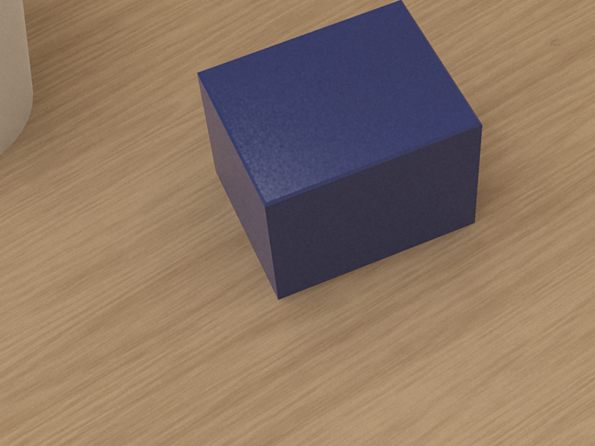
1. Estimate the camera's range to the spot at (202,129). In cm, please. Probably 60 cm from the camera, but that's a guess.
45.3
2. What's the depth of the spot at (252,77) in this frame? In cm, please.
39.8
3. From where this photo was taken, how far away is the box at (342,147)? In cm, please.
38.1
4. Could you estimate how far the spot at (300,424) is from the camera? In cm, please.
39
